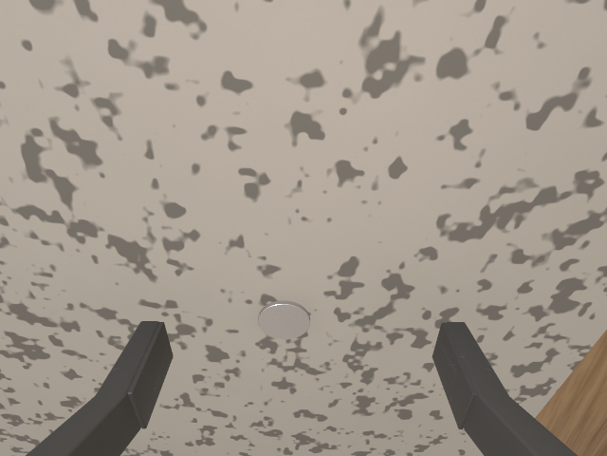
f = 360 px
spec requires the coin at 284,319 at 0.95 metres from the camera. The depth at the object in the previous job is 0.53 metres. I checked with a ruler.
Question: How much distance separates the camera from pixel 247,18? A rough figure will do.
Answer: 0.08 metres

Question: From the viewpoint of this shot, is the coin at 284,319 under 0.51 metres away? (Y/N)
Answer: Y

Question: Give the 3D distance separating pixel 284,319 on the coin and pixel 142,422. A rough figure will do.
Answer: 0.05 metres

